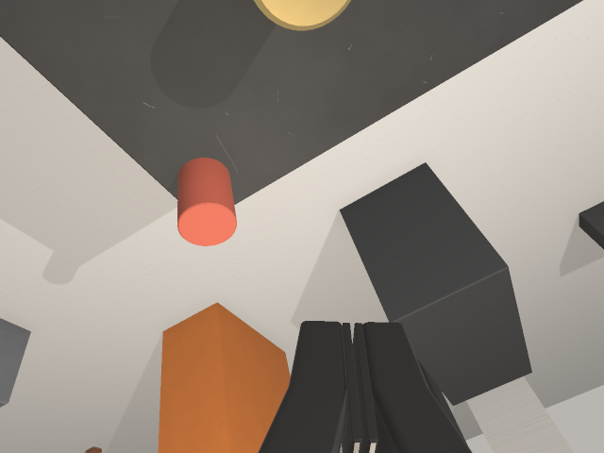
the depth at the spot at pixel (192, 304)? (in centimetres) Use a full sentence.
The distance from the camera to the spot at pixel (192, 304) is 164 centimeters.
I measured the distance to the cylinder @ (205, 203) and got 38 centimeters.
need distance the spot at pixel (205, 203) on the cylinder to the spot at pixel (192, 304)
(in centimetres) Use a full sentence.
The Euclidean distance from the spot at pixel (205, 203) on the cylinder to the spot at pixel (192, 304) measures 137.1 centimeters.
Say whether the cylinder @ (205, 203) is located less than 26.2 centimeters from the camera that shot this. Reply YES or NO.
NO
